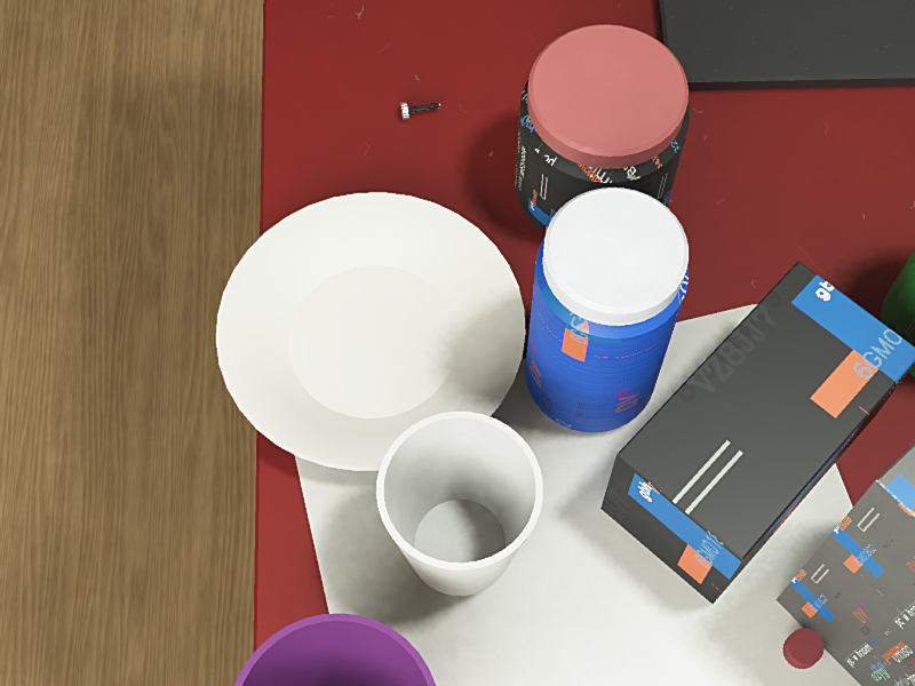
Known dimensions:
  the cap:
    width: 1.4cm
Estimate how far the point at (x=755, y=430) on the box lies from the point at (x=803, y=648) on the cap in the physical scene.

about 8.2cm

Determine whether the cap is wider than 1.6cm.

nope

